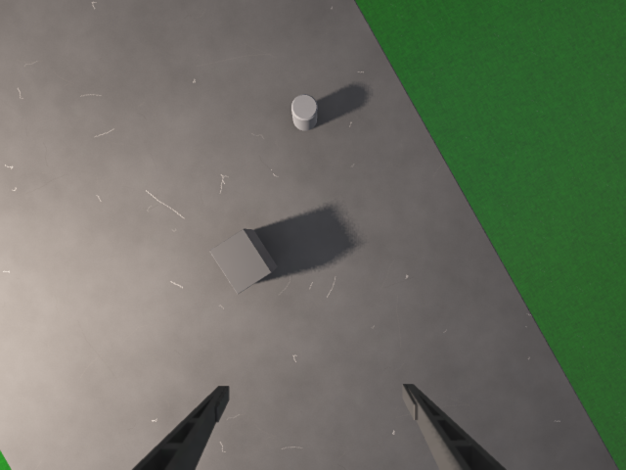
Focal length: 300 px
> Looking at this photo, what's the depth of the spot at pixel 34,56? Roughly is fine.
approx. 0.29 m
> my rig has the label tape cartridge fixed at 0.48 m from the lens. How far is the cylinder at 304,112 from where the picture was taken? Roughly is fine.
approx. 0.26 m
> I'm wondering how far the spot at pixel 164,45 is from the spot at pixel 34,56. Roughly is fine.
approx. 0.12 m
